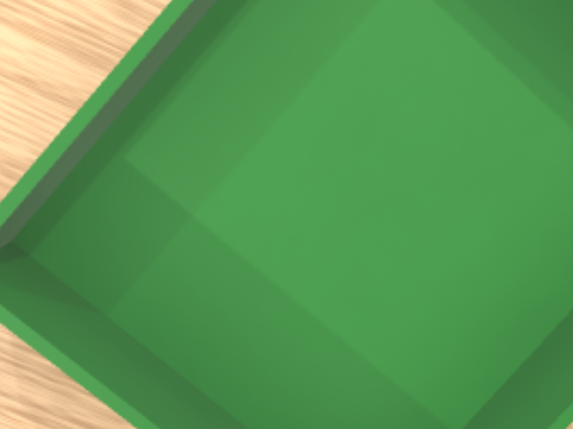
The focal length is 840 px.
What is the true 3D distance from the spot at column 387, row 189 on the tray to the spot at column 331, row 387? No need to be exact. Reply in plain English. ~7 centimeters
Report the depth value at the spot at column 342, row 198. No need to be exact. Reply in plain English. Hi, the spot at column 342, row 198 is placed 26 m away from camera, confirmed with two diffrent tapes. Roughly 26 centimeters. The 26 m figure must have the wrong number or unit.
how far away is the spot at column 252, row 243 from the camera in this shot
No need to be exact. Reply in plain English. I'd estimate 27 centimeters.
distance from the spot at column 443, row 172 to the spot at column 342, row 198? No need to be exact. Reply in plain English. My estimate is 3 centimeters.
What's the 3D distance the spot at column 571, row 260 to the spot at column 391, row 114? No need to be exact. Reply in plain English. It comes to 8 centimeters.
